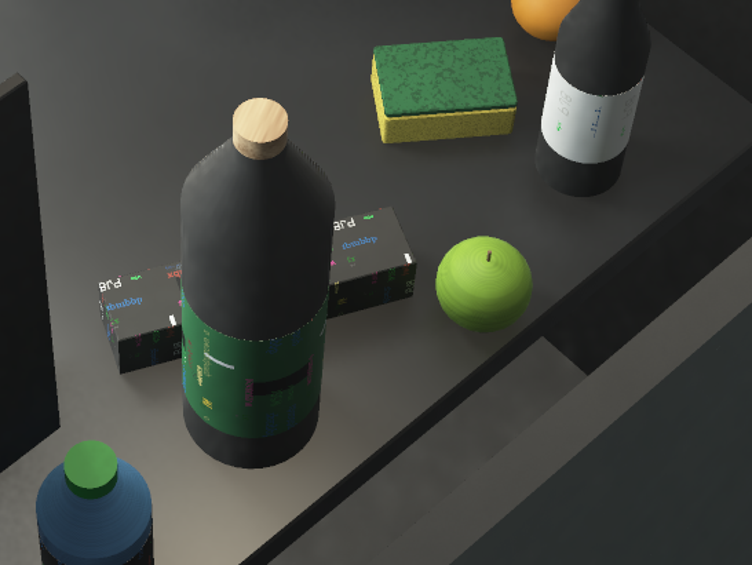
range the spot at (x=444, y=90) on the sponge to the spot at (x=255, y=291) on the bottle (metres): 0.35
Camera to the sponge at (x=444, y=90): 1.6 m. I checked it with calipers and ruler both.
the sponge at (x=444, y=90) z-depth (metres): 1.6
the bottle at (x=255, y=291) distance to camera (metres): 1.3
